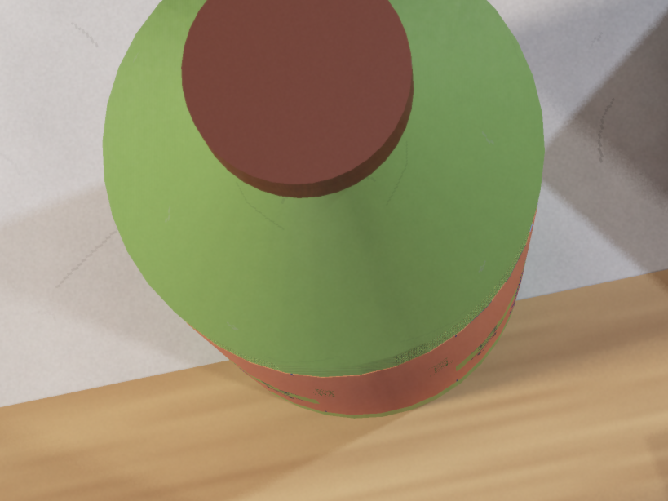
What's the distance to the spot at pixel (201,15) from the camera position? 33.6 centimeters.
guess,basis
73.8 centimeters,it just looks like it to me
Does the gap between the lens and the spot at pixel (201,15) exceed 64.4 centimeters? No.
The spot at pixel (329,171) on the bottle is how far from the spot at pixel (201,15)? 2.7 centimeters.
